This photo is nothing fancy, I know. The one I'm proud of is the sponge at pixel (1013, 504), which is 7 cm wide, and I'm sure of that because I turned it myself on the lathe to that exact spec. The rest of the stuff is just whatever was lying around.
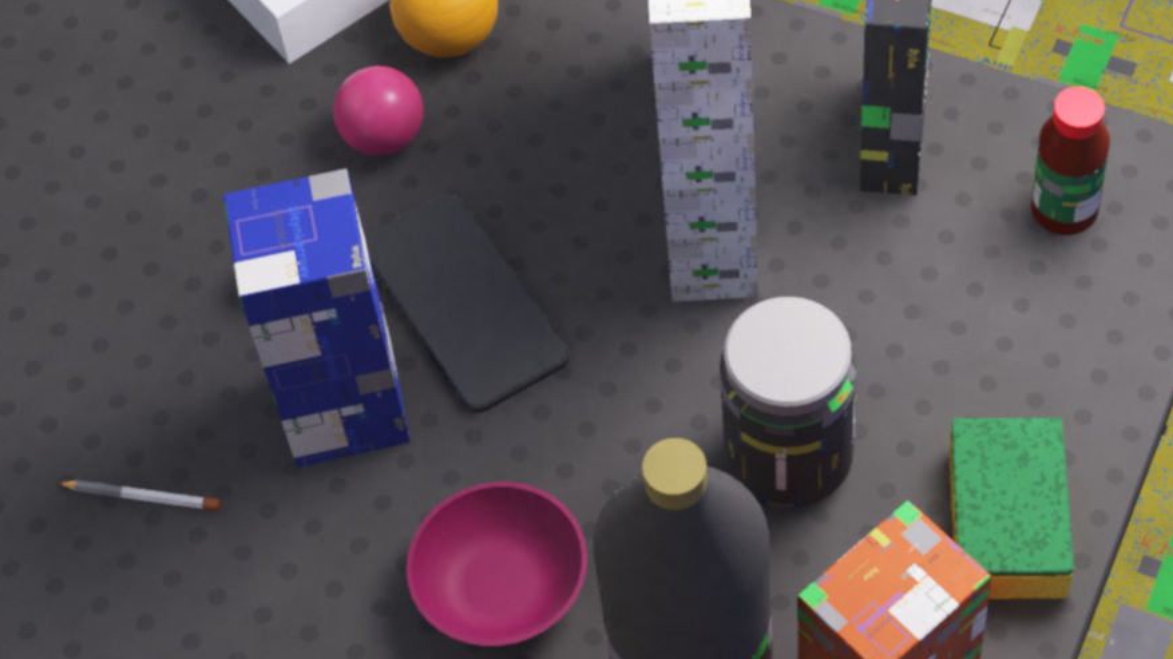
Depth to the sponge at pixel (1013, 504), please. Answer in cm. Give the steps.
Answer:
Physical size: about 7.0 cm (as stated)
Opposite edges: (953, 511), (1068, 505)
Size in the image = sqrt((1068 - 953)^2 + (511 - 505)^2) = 115 px
Focal length: about 2580 px
Distance = focal length * physical size / size in the image = 2580 * 7.0 / 115 = 157.0 cm
